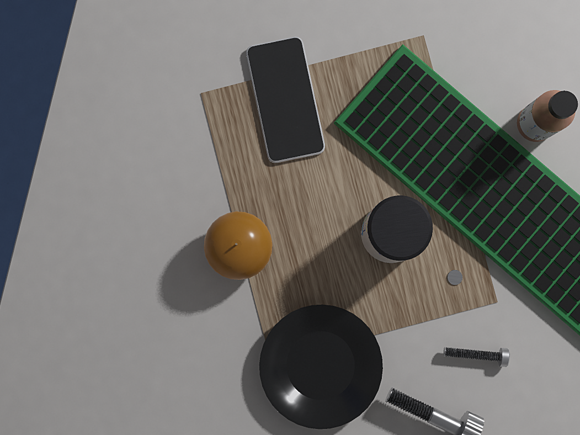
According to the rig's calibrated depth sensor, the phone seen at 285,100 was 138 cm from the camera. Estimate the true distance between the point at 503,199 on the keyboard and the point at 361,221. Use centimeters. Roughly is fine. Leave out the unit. 20
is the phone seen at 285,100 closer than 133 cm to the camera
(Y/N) N
